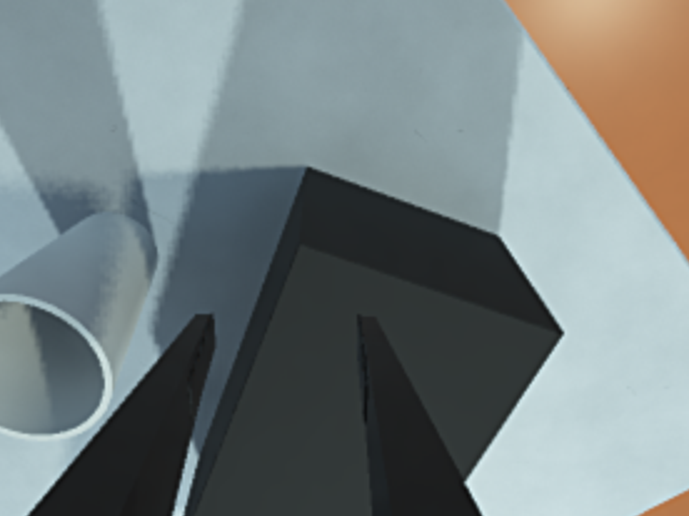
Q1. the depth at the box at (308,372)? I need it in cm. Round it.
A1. 24

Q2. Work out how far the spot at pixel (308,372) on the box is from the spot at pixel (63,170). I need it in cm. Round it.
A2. 17

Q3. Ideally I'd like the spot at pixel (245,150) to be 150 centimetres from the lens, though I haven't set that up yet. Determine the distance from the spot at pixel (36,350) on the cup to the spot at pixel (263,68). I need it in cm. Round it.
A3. 17

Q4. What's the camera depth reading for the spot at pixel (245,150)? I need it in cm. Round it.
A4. 30

